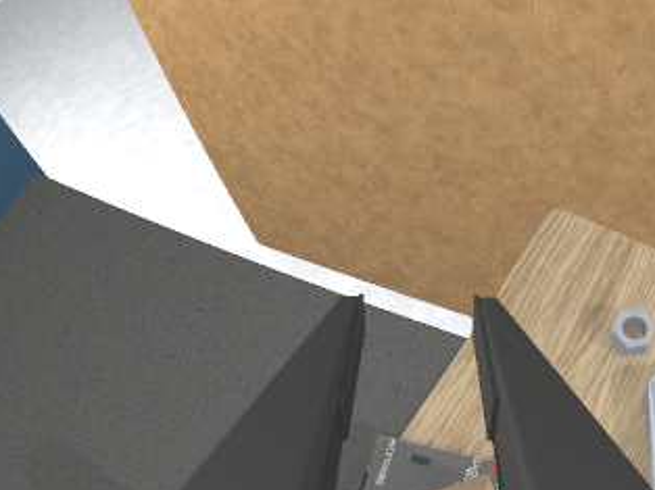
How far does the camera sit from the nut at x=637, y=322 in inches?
18.5 inches.

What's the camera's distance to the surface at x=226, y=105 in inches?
42 inches.

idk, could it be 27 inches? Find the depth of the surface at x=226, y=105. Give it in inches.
42 inches.

